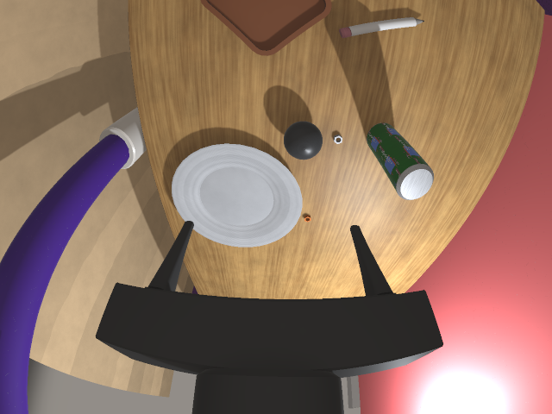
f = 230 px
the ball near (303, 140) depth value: 289 mm
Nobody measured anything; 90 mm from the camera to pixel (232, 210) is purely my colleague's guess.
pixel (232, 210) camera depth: 445 mm
